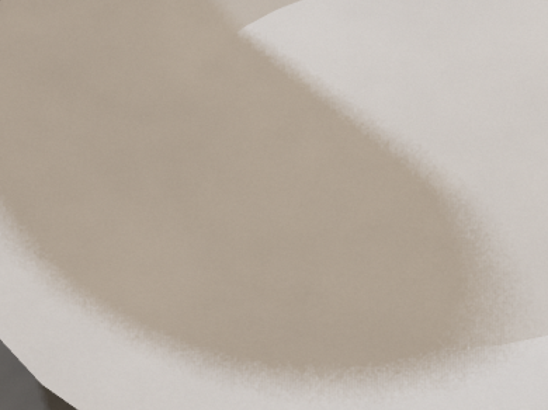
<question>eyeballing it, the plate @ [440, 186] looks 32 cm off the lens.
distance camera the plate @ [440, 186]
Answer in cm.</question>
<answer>26.2</answer>
